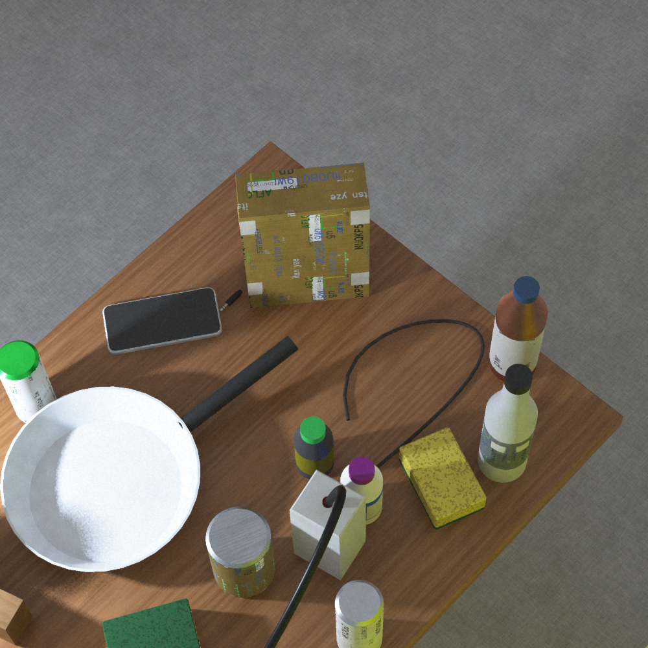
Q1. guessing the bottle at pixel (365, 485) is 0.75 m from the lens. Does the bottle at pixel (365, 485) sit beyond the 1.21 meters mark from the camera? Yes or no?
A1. yes

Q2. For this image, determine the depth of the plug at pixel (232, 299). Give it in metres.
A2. 2.01 meters

